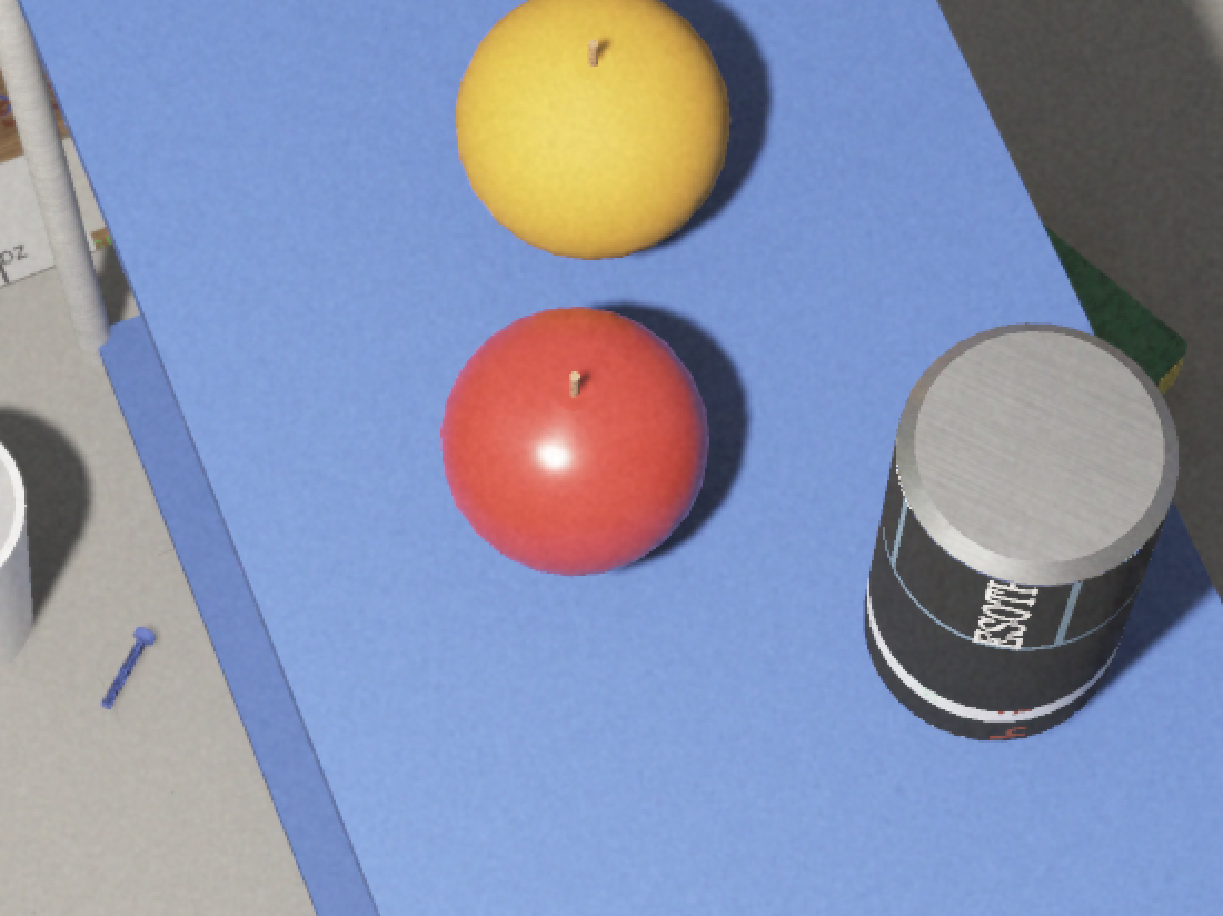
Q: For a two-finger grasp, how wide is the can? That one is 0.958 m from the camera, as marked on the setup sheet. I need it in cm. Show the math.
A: Depth: about 95.8 cm (your figure)
Edge pixels: (886, 489), (1143, 575)
Span in pixels = sqrt((1143 - 886)^2 + (575 - 489)^2) = 271 px
Focal length: about 4120 px
Actual span = depth * span in pixels / focal length = 95.8 * 271 / 4120 = 6.3 cm
